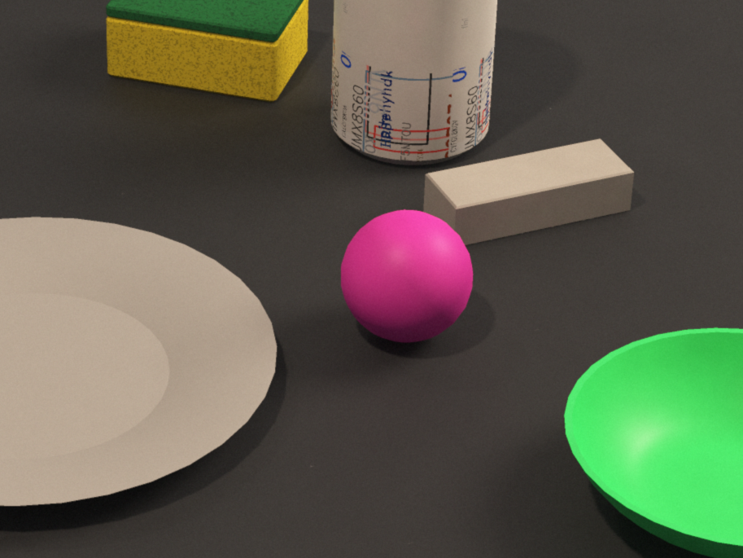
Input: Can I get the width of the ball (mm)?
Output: Approximately 56 mm.
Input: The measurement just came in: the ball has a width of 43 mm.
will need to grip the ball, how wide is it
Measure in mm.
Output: 43 mm.
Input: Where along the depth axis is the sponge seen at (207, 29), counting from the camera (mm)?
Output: Approximately 992 mm.
